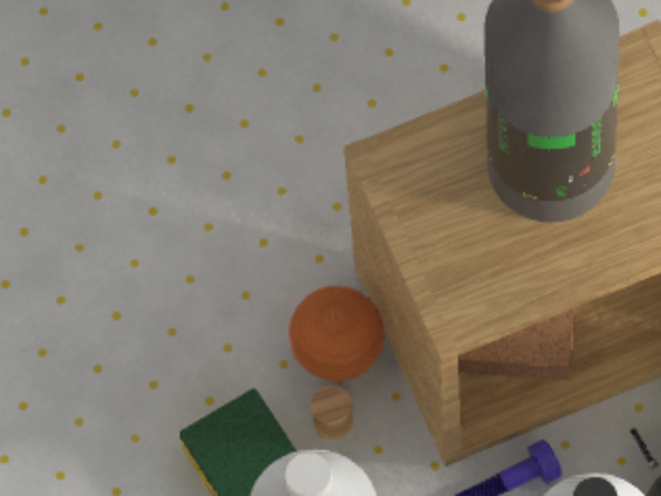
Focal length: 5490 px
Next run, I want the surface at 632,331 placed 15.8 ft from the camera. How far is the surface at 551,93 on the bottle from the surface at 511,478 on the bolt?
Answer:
approx. 1.5 ft
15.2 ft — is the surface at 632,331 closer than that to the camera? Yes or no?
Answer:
yes
